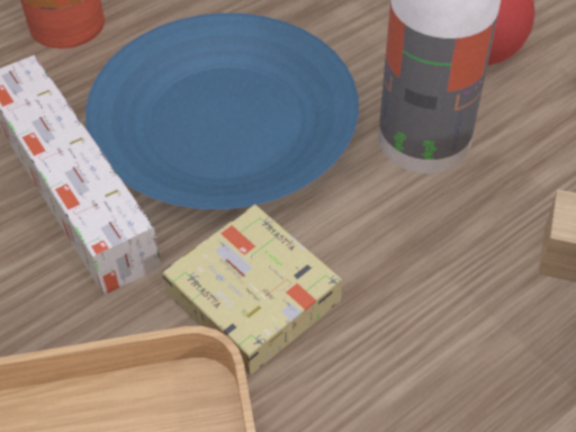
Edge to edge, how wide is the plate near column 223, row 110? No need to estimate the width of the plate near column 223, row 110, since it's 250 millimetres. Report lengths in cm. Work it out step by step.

Actual span = 25.0 cm (your figure)
There's nothing to calculate: the width is 25.0 cm.
